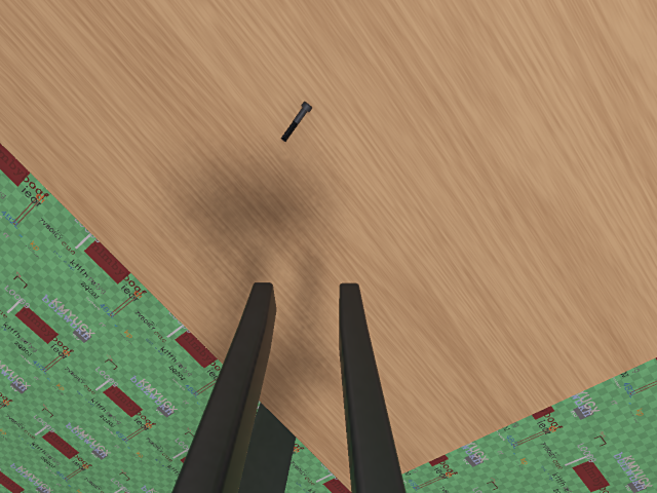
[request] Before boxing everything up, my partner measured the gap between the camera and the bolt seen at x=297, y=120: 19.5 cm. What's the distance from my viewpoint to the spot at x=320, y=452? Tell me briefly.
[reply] The spot at x=320, y=452 has a depth from the camera of 28.2 cm.
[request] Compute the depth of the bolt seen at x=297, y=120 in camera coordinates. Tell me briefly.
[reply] Measured from the camera, the bolt seen at x=297, y=120 is 19.5 cm away.
